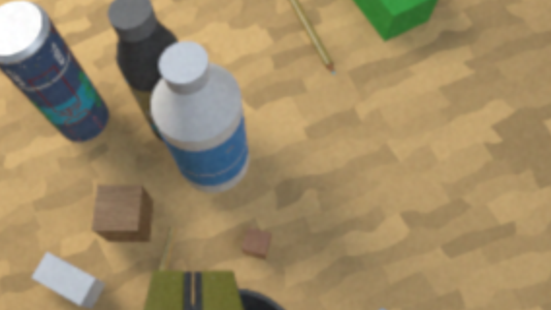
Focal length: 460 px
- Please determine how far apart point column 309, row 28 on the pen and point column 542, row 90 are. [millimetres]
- My estimate is 201 millimeters.
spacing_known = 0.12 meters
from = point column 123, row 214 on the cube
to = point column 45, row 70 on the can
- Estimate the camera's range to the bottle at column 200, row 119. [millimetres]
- The depth is 292 millimeters.
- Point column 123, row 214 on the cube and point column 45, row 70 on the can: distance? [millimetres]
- No need to estimate: it's 120 millimeters.
